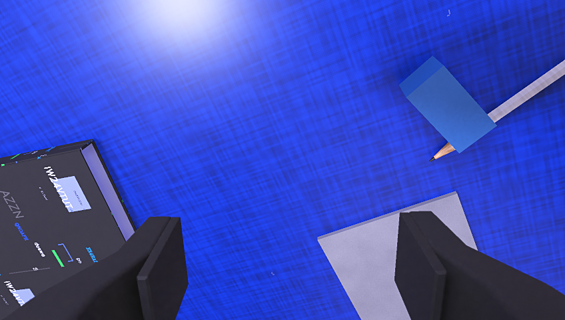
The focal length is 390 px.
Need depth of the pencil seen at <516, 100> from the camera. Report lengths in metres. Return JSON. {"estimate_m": 0.233}
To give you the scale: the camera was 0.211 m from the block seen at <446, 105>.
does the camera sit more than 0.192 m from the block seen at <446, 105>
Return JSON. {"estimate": true}
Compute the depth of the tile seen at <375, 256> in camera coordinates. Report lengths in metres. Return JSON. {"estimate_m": 0.286}
